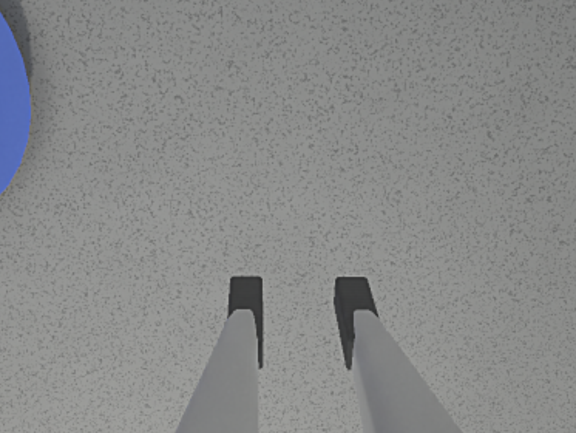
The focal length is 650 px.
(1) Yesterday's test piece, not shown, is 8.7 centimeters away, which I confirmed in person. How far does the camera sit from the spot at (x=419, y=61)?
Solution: About 33 centimeters
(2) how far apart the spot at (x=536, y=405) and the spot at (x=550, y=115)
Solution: About 19 centimeters
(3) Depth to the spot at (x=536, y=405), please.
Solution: About 42 centimeters
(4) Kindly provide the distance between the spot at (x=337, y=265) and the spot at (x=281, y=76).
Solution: About 11 centimeters
